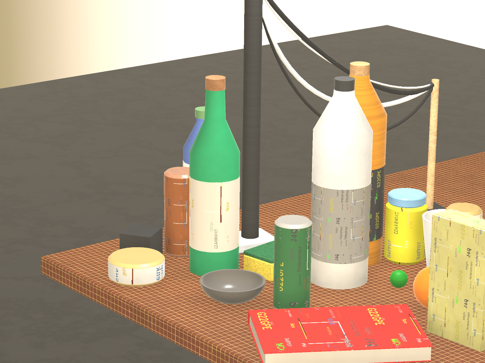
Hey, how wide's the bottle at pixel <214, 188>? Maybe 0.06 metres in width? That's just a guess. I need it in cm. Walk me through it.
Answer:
Depth: about 252.4 cm
Opposite edges: (189, 175), (239, 175)
Apparent span = 239 - 189 = 50 px
Focal length: about 1690 px
True span = depth * apparent span / focal length = 252.4 * 50 / 1690 = 7.5 cm
